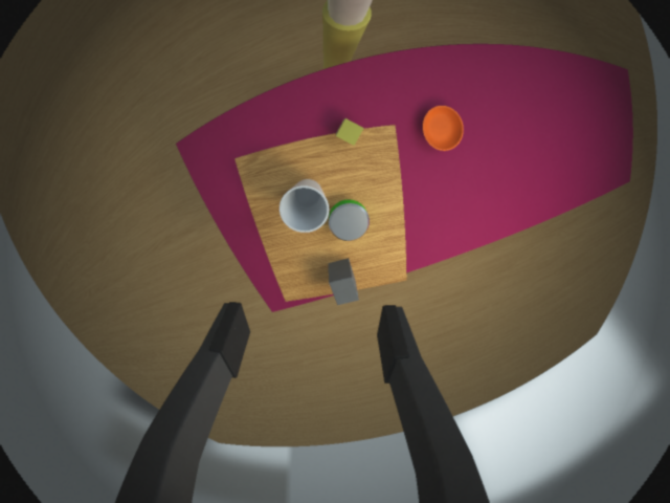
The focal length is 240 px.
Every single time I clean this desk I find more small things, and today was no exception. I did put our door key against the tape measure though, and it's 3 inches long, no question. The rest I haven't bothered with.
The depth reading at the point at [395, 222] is 21 inches.
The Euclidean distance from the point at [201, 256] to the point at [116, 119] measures 42 inches.
